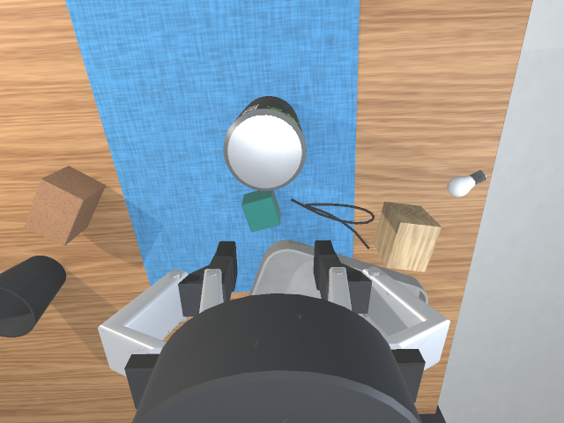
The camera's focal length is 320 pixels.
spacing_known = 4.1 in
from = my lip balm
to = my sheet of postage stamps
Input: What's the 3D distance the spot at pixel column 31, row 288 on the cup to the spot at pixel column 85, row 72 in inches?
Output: 10.1 in.
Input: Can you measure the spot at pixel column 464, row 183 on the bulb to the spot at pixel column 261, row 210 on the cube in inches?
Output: 9.3 in.
